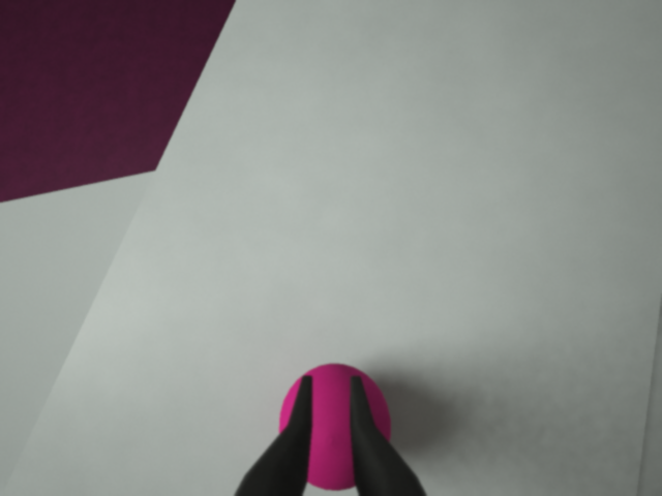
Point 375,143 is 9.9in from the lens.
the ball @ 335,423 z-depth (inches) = 6
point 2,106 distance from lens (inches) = 64.3
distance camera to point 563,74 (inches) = 9.8
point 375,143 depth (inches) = 9.9
